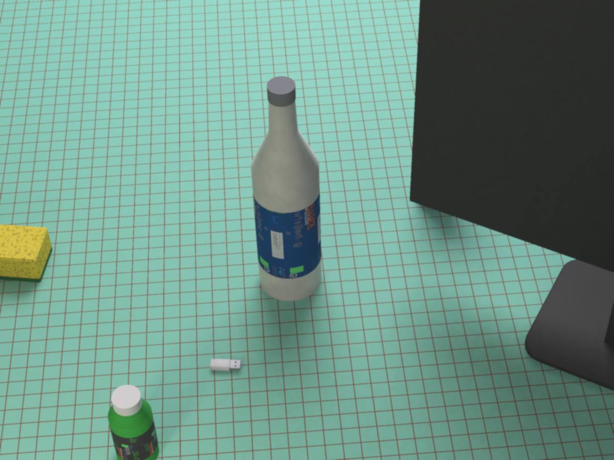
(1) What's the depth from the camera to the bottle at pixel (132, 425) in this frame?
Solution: 1.26 metres
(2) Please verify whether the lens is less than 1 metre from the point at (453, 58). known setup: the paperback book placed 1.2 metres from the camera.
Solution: no
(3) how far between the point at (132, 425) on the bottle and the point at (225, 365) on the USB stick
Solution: 0.17 metres
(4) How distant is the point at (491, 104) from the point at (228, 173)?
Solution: 0.46 metres
